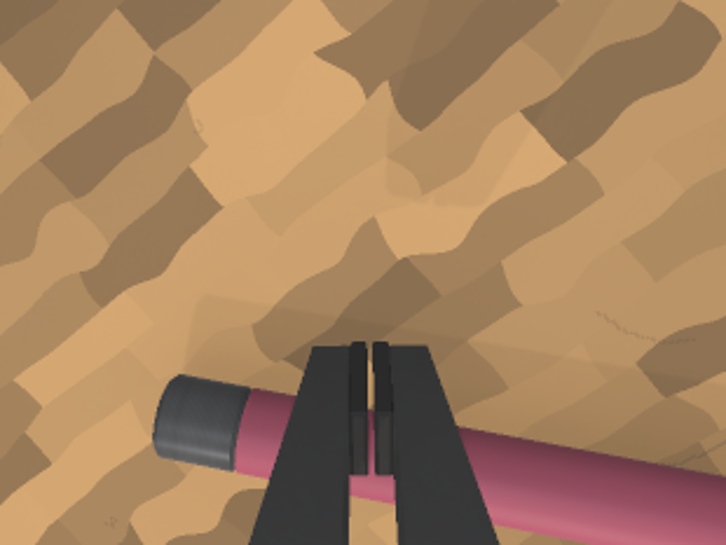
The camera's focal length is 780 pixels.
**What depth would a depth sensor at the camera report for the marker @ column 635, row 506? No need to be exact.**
13 centimeters

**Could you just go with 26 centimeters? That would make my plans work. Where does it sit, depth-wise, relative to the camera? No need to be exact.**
13 centimeters

